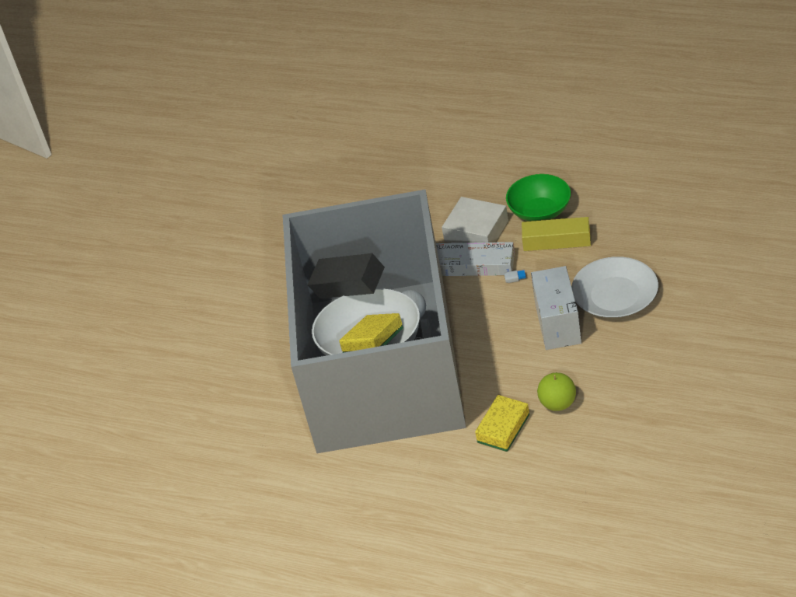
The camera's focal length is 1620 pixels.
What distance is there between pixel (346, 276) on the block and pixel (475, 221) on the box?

Approximately 0.39 m.

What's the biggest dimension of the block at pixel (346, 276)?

Approximately 0.13 m.

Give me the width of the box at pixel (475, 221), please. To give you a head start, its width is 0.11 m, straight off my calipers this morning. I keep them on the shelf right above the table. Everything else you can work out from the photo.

0.11 m.

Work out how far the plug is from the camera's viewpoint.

Approximately 3.13 m.

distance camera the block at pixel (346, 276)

Approximately 2.91 m.

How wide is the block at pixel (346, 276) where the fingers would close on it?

Approximately 0.07 m.

